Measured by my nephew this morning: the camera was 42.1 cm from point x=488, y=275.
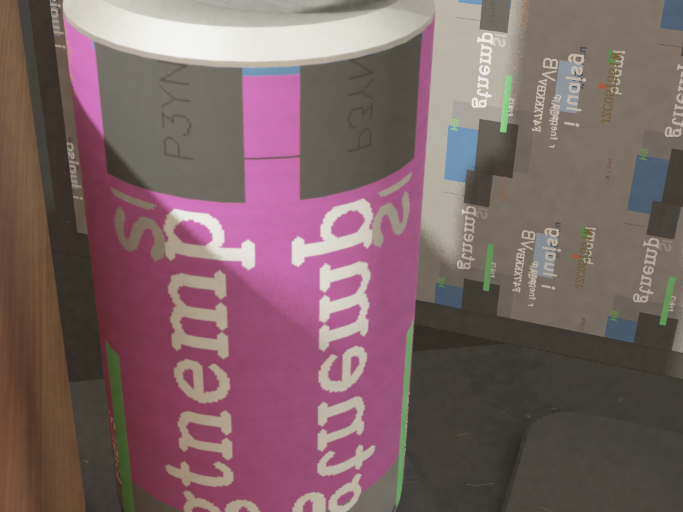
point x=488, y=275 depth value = 42.1 cm
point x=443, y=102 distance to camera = 39.2 cm
